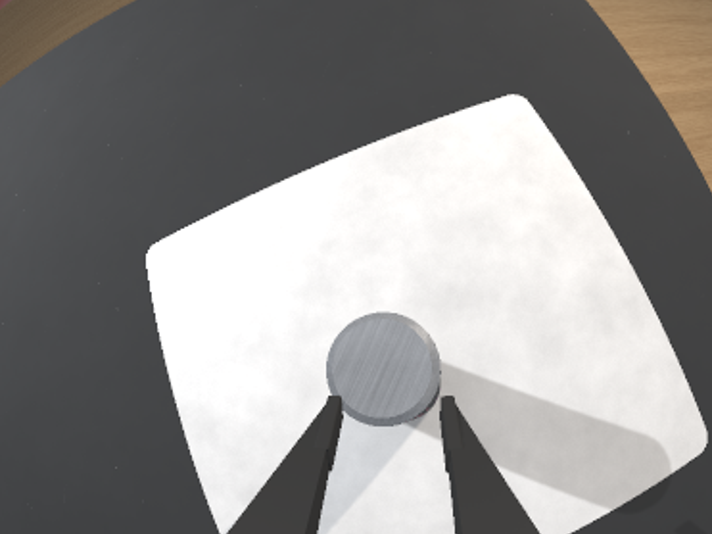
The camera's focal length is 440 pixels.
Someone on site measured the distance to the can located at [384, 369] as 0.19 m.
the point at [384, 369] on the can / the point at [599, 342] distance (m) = 0.21
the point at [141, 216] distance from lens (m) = 0.42
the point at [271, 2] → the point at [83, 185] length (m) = 0.33
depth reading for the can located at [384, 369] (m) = 0.19
